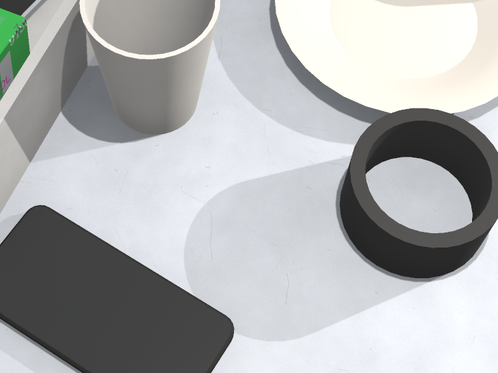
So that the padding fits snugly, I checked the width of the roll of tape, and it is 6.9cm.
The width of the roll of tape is 6.9cm.
